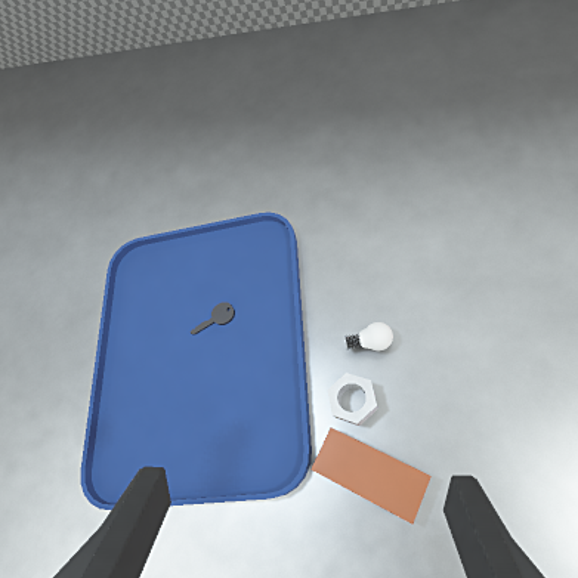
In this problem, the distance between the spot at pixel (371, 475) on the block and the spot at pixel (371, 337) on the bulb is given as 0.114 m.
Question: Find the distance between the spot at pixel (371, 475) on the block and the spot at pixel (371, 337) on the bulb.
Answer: 0.114 m

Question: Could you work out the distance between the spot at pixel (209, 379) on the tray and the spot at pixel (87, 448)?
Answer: 0.135 m

